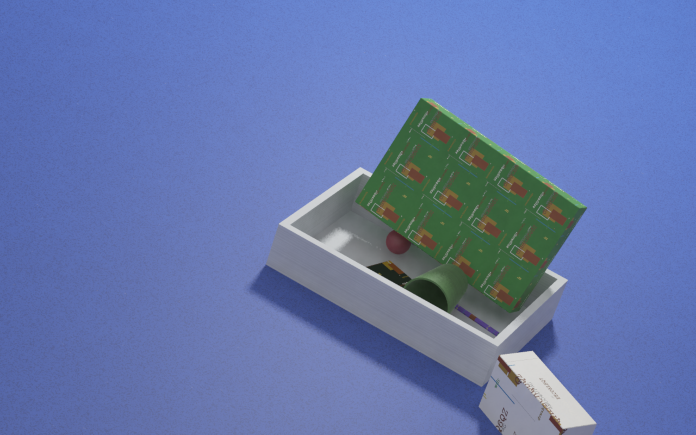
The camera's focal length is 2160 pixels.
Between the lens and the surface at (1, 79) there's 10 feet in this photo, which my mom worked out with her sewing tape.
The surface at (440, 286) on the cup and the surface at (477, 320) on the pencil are 0.3 feet apart.
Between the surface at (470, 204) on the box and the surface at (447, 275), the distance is 0.4 feet.
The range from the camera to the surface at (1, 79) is 10 feet.
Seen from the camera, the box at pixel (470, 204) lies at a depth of 9.4 feet.
